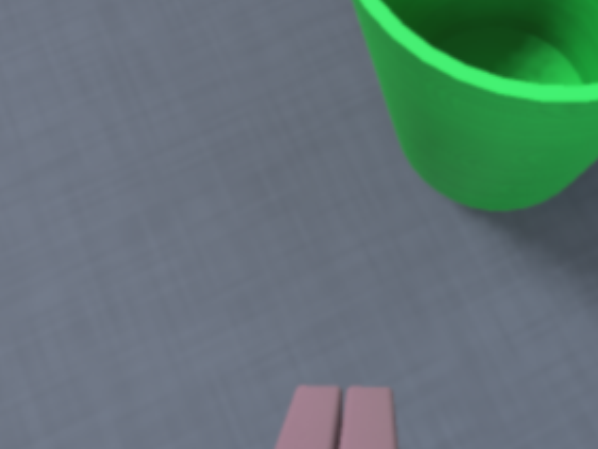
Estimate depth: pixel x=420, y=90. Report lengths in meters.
Estimated at 0.178 metres.

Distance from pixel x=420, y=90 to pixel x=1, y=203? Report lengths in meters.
Somewhere around 0.143 metres.

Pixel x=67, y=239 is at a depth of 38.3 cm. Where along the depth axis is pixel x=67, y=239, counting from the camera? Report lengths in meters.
It's 0.383 metres away.

